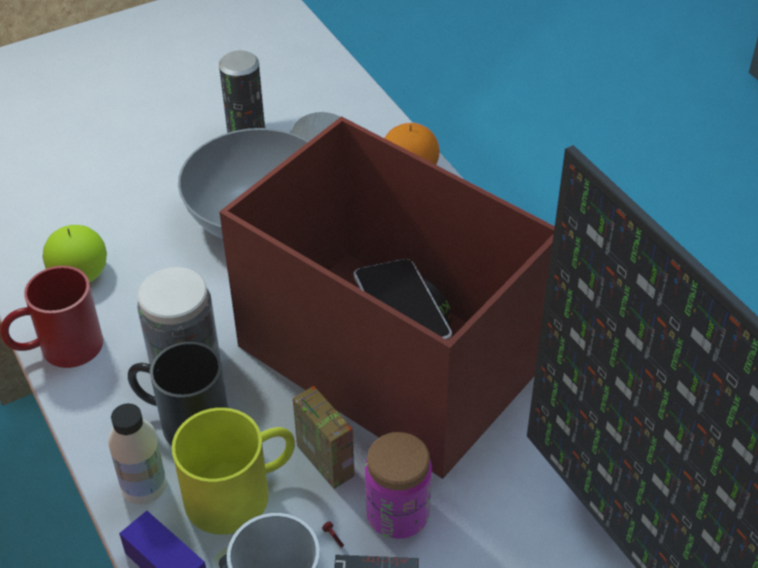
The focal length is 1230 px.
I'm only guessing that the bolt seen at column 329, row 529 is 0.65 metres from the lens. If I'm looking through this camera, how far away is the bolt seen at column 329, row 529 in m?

1.26 metres

